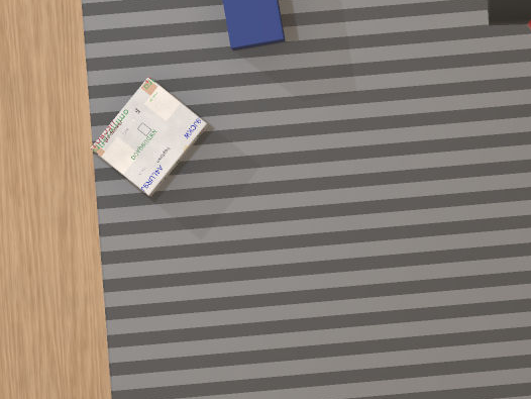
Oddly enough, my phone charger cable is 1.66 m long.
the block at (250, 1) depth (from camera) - 3.06 m
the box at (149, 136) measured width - 0.07 m
